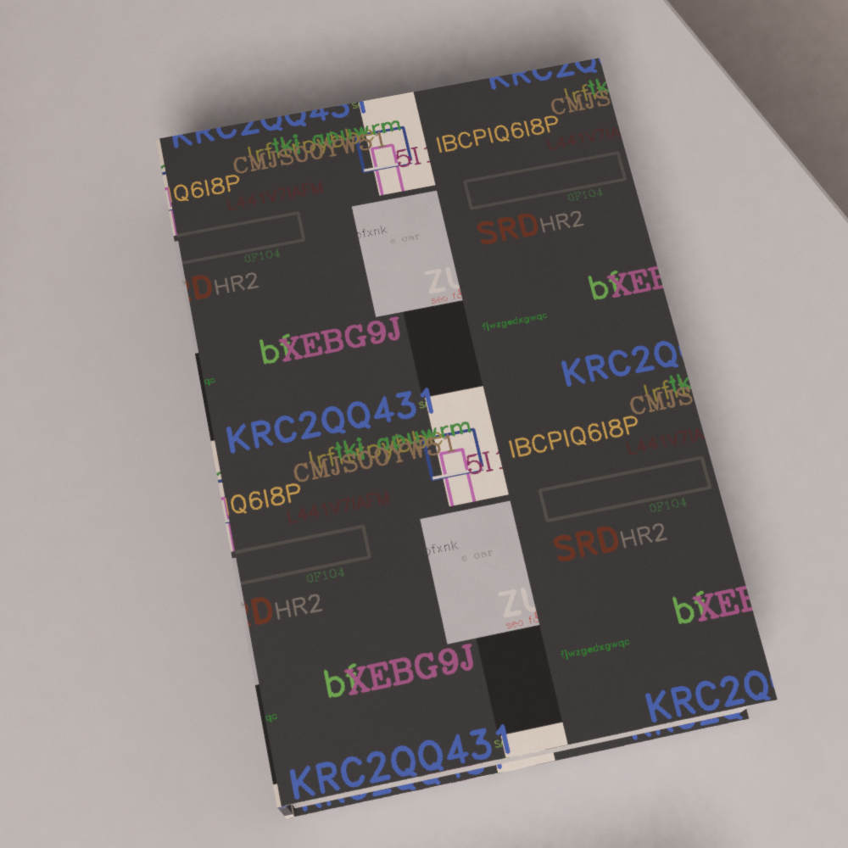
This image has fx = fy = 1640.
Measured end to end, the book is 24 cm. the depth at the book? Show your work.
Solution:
Actual size ≈ 24.0 cm (given)
Endpoints: (385, 96), (530, 766)
Size in pixels = √((530 - 385)² + (766 - 96)²) = 686 px
Distance from the camera = focal length · actual size / size in pixels = 1640 · 24.0 / 686 = 57.4 cm
